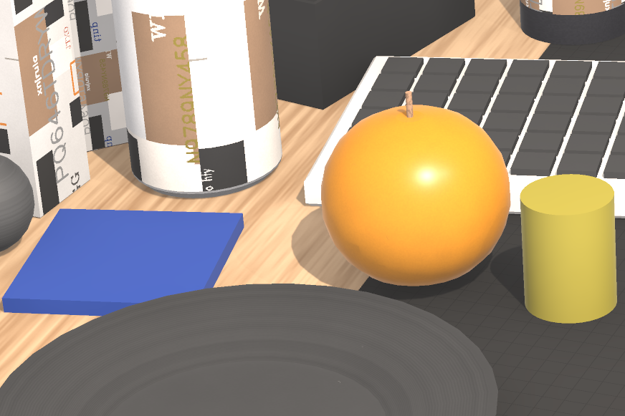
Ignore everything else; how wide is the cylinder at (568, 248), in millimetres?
Around 34 millimeters.
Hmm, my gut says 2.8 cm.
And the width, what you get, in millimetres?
Around 34 millimeters.
